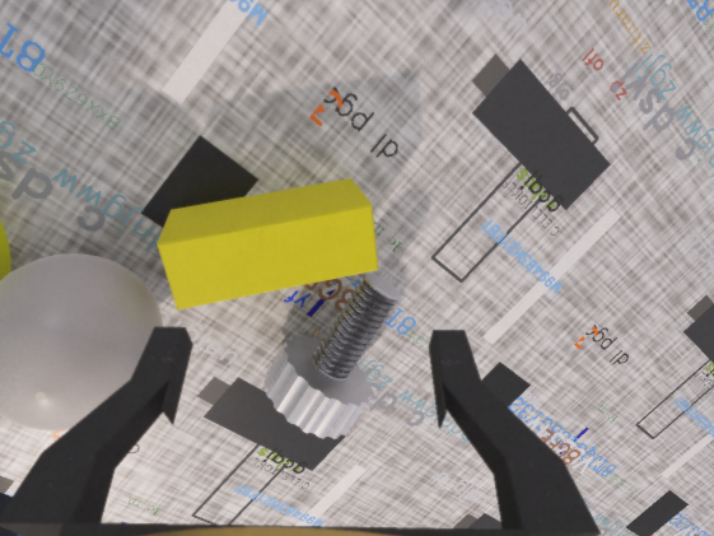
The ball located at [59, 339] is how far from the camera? About 15.5 cm.
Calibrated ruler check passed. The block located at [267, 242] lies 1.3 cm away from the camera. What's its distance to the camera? 1.3 cm can't be right. It looks like about 17.9 cm.
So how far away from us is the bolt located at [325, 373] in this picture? About 22 cm.
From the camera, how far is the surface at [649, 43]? About 22.1 cm.
